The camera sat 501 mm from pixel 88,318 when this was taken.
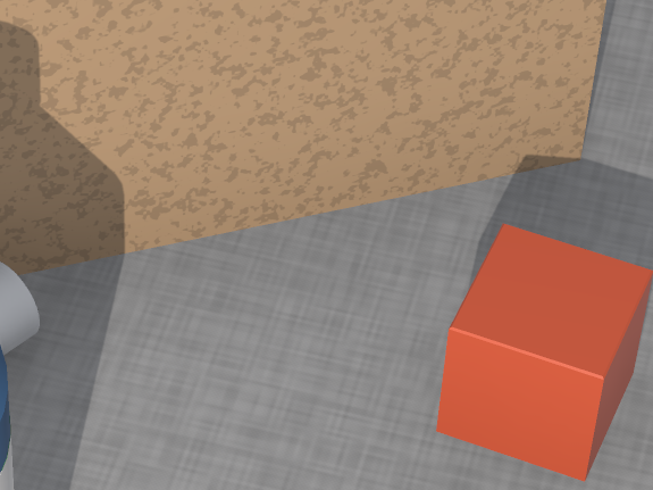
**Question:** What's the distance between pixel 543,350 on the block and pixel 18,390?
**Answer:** Roughly 93 mm

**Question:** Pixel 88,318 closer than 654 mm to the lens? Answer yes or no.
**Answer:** Yes

